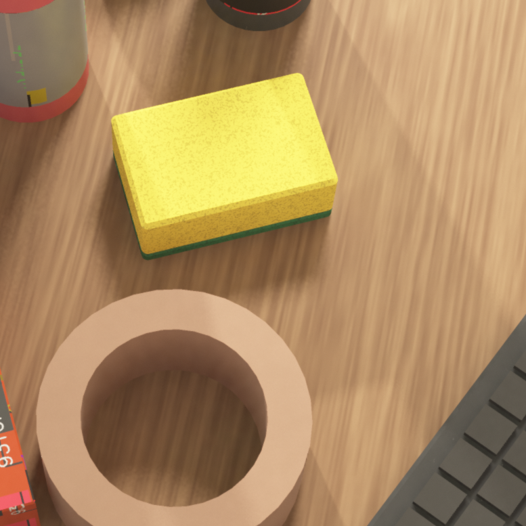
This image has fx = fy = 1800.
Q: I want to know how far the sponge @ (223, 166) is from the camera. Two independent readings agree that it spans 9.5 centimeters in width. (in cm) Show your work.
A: Actual size ≈ 9.5 cm (as stated)
Edge pixels: (122, 190), (324, 141)
Size in pixels = √((324 - 122)² + (190 - 141)²) = 208 px
Depth = focal length × actual size / size in pixels = 1800 × 9.5 / 208 = 82.2 cm
